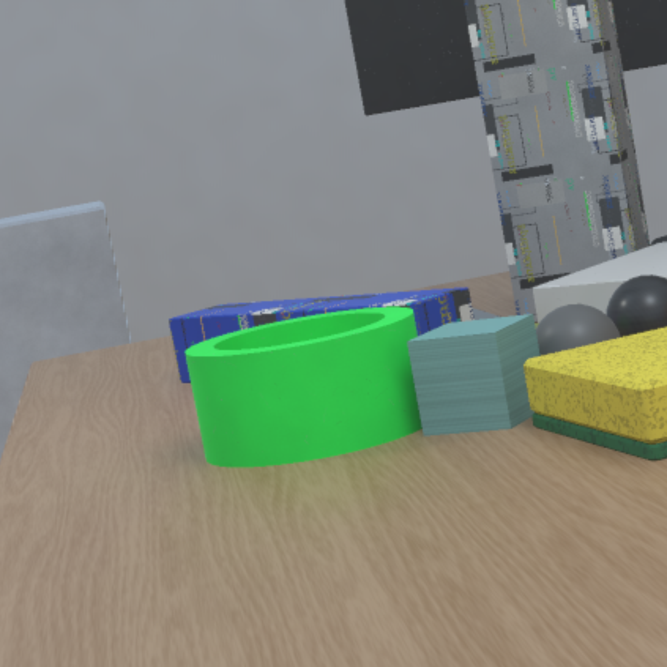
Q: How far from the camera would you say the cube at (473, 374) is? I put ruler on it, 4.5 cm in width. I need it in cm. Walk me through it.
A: Real span ≈ 4.5 cm (your figure)
Endpoints: (415, 383), (523, 371)
Apparent span = sqrt((523 - 415)^2 + (383 - 371)^2) = 109 px
Focal length ≈ 1980 px
Distance from the camera = focal length * real span / apparent span = 1980 * 4.5 / 109 = 81.7 cm
